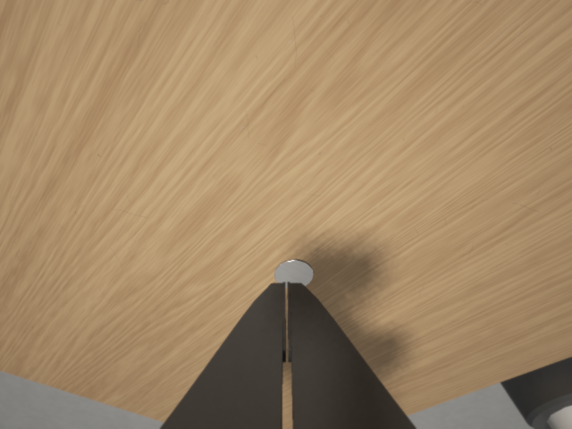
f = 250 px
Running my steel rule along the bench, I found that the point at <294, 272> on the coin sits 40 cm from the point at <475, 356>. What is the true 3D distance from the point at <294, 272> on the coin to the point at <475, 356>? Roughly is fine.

40 cm

